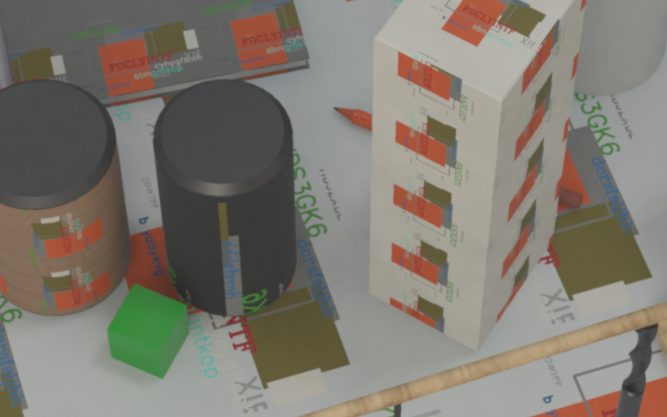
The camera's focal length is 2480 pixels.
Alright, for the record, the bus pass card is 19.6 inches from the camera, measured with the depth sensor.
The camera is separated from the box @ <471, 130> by 42.5 inches.
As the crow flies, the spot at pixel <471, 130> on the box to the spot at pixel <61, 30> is 13 inches.
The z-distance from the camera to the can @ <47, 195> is 45.6 inches.
